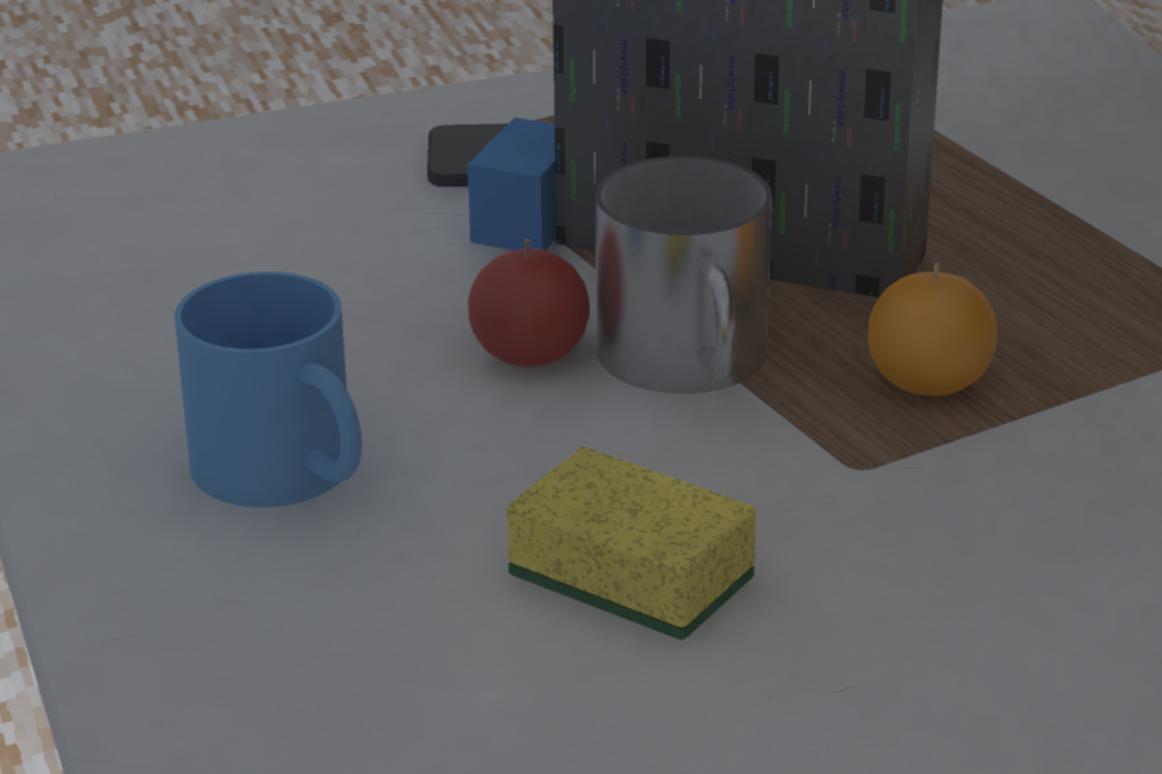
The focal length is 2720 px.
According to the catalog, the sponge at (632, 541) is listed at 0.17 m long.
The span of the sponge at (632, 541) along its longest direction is 0.17 m.
